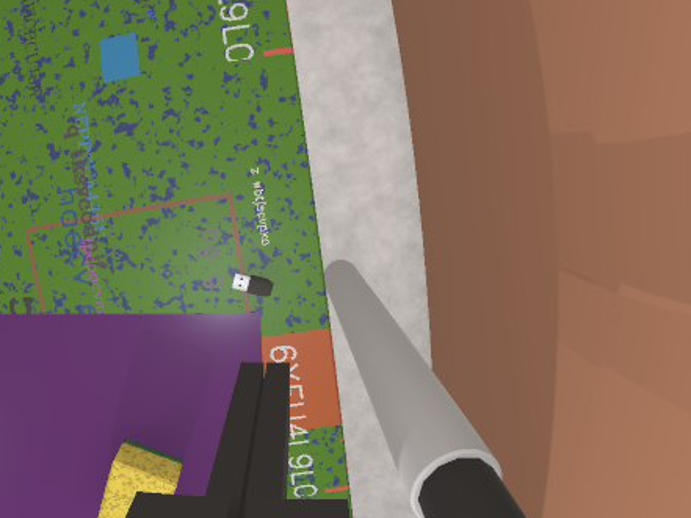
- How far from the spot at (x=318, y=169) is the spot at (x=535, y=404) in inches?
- 30 in.
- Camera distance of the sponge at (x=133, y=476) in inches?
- 14 in.
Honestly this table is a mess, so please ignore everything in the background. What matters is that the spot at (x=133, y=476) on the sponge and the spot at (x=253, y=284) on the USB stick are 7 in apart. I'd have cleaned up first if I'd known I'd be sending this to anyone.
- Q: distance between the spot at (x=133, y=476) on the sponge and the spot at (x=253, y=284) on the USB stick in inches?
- 7 in.
